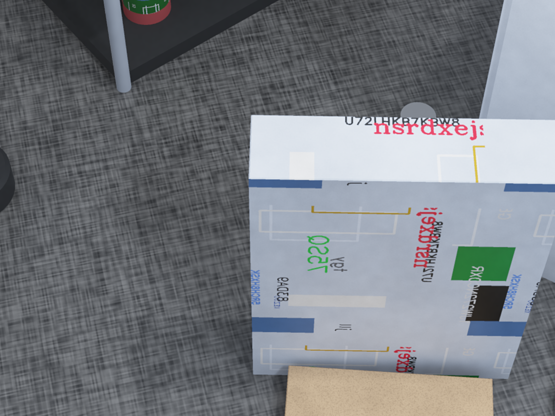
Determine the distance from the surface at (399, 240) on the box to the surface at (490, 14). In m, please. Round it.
About 0.48 m.
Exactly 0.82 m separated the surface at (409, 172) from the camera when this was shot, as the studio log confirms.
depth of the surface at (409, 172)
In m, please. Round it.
Depth: 0.82 m.
